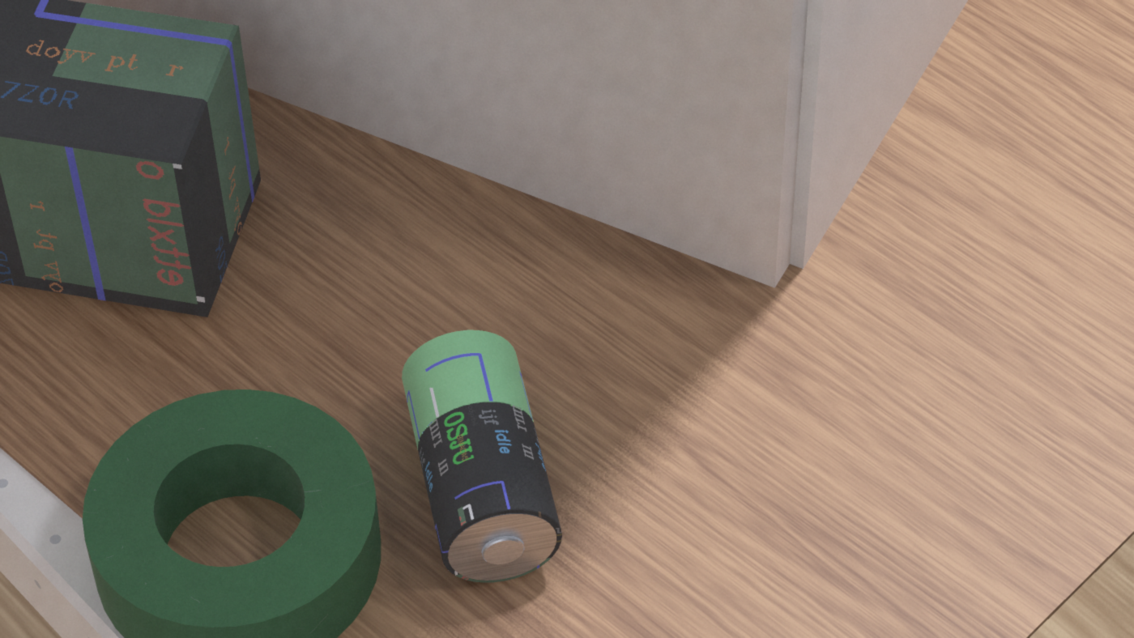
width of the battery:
2.5 centimetres
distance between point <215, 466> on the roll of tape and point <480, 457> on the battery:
6.1 centimetres
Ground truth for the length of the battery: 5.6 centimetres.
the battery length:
5.6 centimetres
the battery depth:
61.1 centimetres
